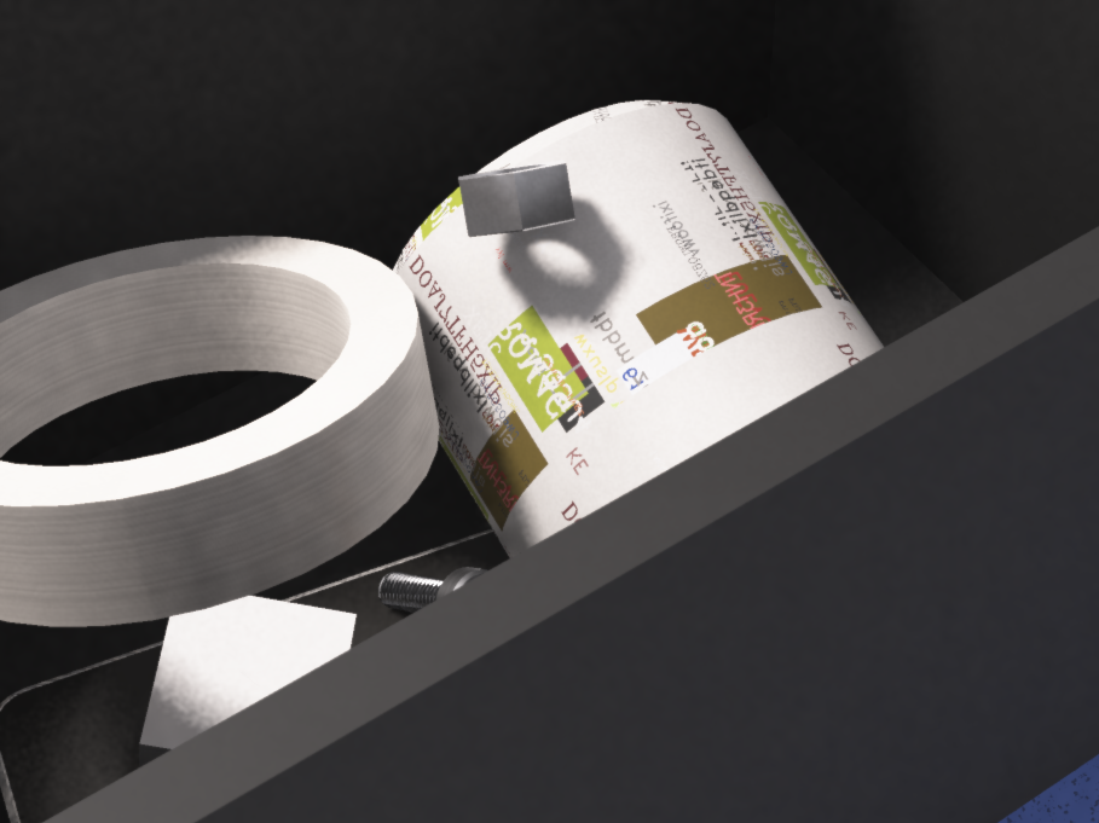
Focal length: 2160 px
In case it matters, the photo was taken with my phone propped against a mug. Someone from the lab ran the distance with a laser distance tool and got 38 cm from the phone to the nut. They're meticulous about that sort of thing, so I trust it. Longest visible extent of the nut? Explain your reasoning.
Distance ≈ 38.0 cm, as given
Opposite edges: (463, 207), (570, 190)
Size in pixels = √((570 − 463)² + (207 − 190)²) = 108 px
Real size = distance × size in pixels / focal length = 38.0 × 108 / 2160 = 1.9 cm
